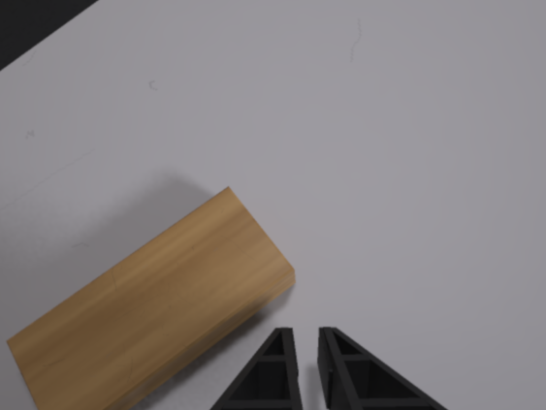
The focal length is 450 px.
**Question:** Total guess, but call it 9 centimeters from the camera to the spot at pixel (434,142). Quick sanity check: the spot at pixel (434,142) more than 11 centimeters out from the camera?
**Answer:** Yes

